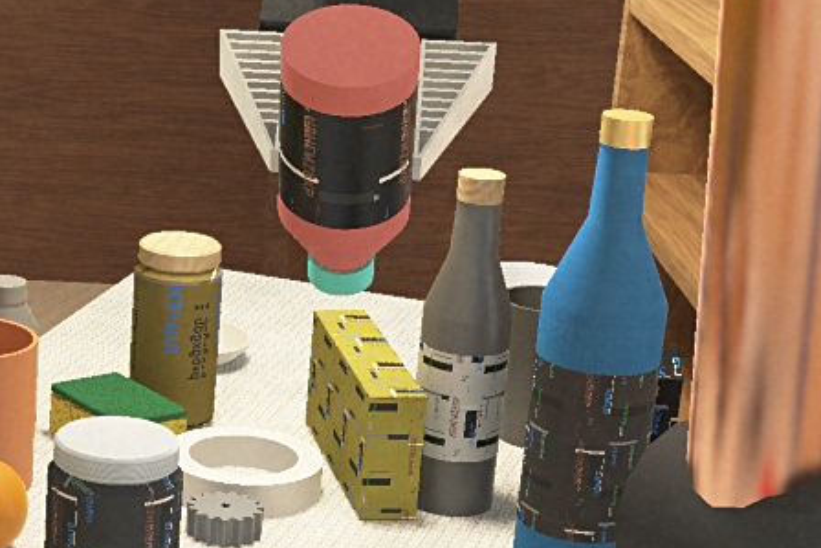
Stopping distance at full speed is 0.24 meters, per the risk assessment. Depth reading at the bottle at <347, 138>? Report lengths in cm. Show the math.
Actual span ≈ 5.7 cm
Edges: (279, 148), (413, 152)
Apparent span = √((413 - 279)² + (152 - 148)²) = 134 px
Focal length ≈ 2260 px
Depth = focal length · actual span / apparent span = 2260 · 5.7 / 134 = 96.1 cm
